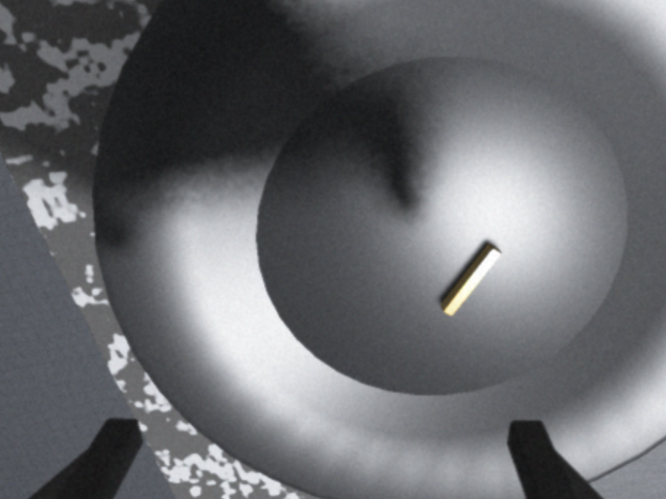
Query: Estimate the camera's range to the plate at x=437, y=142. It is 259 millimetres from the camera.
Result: 259 millimetres
